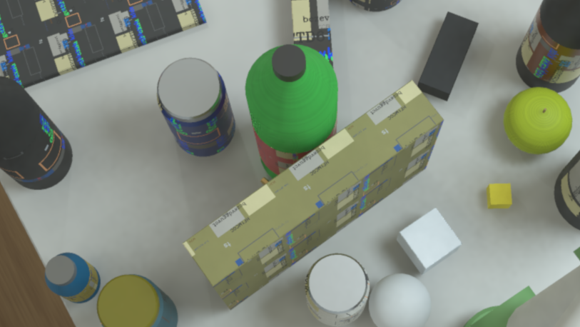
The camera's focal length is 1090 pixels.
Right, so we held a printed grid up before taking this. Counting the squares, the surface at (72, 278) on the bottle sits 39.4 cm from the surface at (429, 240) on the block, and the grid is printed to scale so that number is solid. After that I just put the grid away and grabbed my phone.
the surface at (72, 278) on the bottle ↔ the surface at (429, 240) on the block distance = 39.4 cm
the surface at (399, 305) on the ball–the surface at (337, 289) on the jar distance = 8.3 cm
